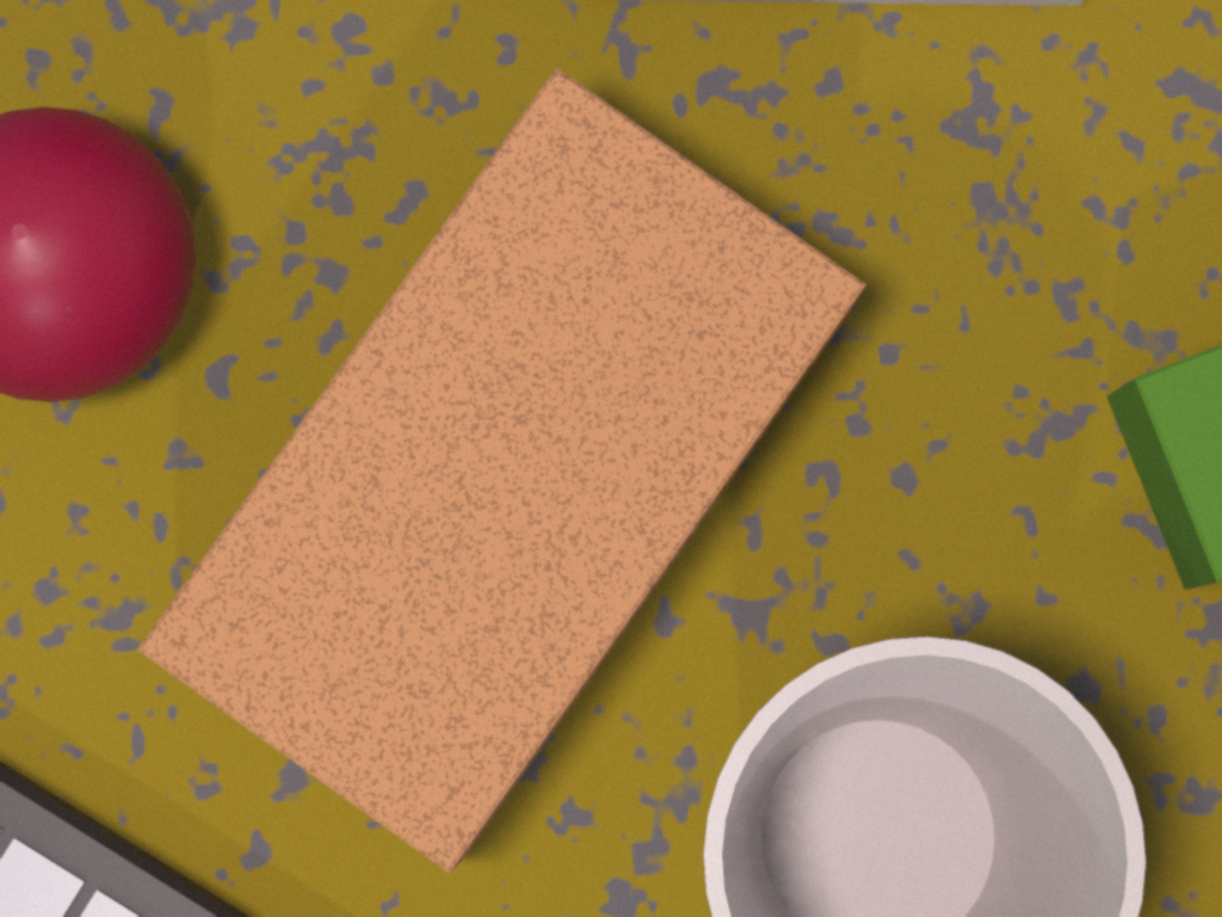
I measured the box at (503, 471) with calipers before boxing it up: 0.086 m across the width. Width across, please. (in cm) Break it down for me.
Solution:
Real span ≈ 8.6 cm (given)
No estimate is needed, so the answer is 8.6 cm.
